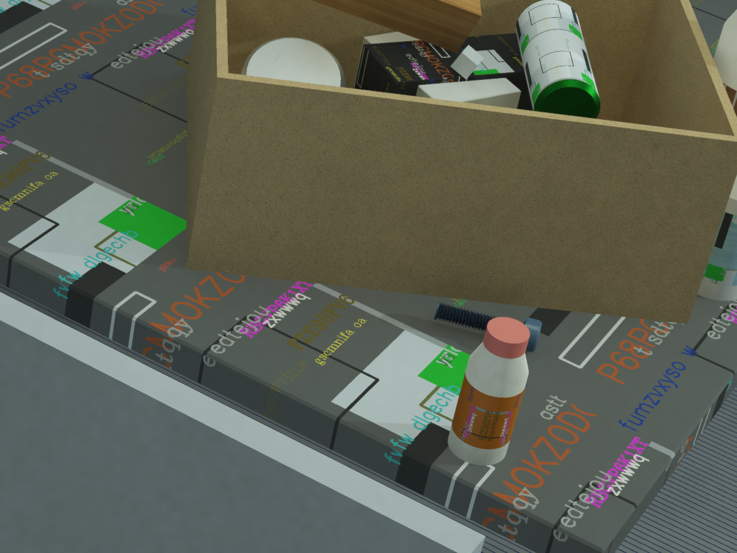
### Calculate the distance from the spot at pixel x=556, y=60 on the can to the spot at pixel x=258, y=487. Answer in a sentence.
The Euclidean distance from the spot at pixel x=556, y=60 on the can to the spot at pixel x=258, y=487 measures 70 cm.

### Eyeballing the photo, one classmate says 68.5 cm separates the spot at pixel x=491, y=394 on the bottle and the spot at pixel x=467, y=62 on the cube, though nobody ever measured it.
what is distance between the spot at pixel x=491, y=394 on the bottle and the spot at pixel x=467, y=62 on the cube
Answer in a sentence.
The distance from the spot at pixel x=491, y=394 on the bottle to the spot at pixel x=467, y=62 on the cube is 36.9 cm.

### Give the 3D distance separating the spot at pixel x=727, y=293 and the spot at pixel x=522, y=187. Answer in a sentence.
The spot at pixel x=727, y=293 and the spot at pixel x=522, y=187 are 22.6 cm apart.

